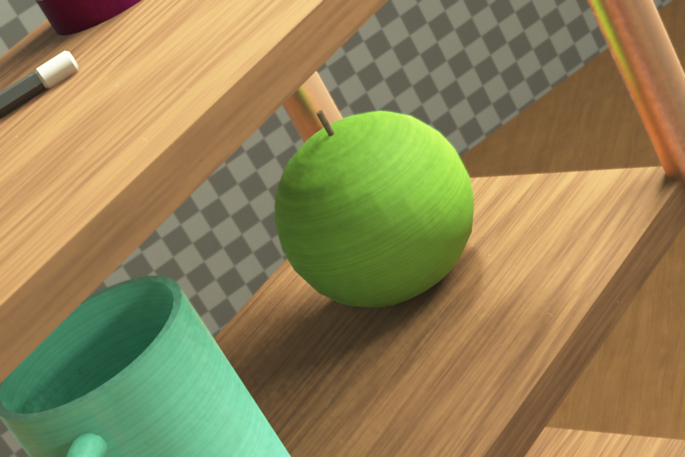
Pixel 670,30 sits 404.1 centimeters from the camera.
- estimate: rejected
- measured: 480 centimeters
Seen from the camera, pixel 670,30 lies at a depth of 480 centimeters.
